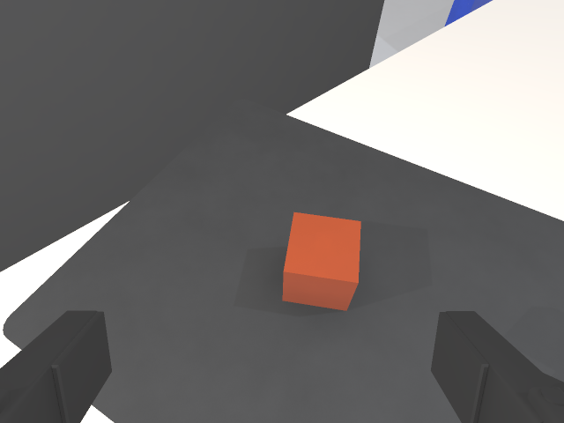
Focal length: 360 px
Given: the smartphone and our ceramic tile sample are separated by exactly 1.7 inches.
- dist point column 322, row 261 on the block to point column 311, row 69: 31 inches.
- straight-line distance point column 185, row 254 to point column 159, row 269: 1 inch.
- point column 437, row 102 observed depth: 17 inches.
